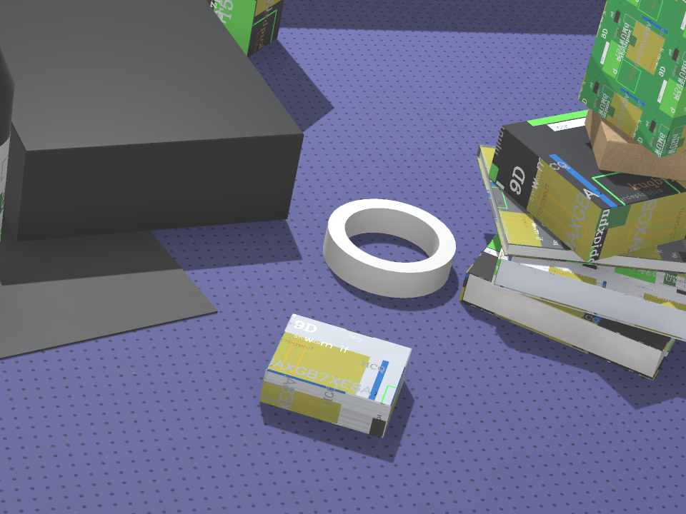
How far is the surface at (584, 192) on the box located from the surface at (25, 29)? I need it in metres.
That's roughly 0.47 m.
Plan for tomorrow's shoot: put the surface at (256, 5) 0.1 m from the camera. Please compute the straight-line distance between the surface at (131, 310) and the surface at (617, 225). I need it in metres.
Approximately 0.37 m.
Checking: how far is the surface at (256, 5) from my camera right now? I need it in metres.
Somewhere near 1.65 m.
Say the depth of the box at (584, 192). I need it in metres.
I'd say 1.35 m.
